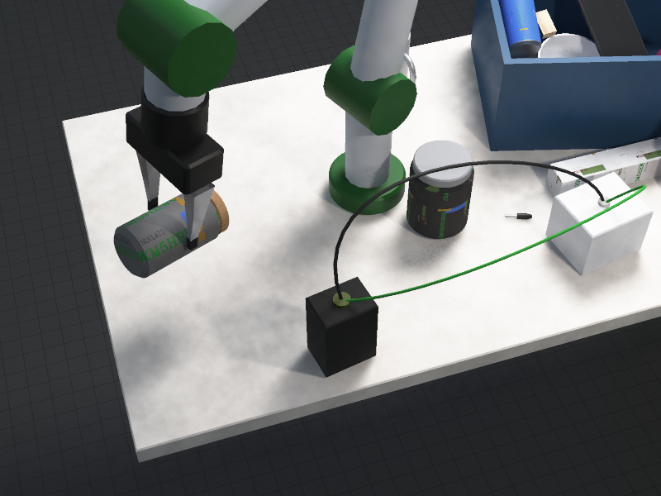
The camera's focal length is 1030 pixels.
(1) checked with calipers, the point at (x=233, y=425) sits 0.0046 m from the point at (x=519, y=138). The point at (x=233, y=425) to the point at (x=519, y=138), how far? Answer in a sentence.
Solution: That 0.0046 m doesn't fit this picture. I'd estimate 0.63 m.
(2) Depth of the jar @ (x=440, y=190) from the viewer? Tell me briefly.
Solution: Around 1.38 m.
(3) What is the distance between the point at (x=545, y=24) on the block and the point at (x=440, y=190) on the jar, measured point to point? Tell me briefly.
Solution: Straight line: 0.4 m.
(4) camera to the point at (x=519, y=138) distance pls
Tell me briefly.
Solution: 1.56 m.
